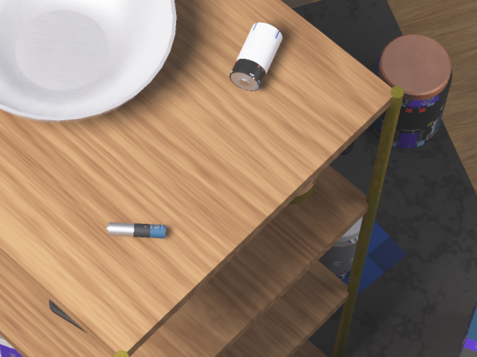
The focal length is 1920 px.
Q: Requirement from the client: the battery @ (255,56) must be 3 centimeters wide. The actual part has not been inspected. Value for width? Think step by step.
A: Depth: about 151.9 cm
Edges: (241, 50), (270, 63)
Apparent size = sqrt((270 - 241)^2 + (63 - 50)^2) = 32 px
True size = depth * apparent size / focal length = 151.9 * 32 / 1920 = 2.5 cm
